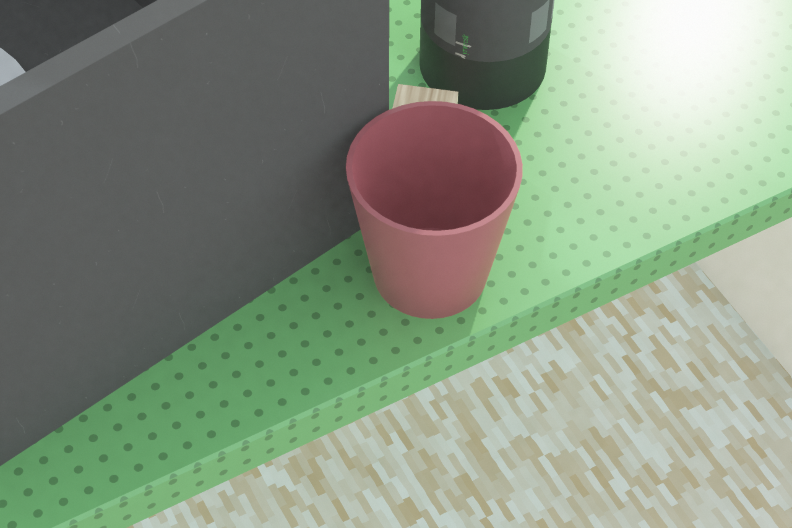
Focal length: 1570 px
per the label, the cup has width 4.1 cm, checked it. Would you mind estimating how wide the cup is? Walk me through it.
True size = 4.1 cm, as given
So the width is 4.1 cm.
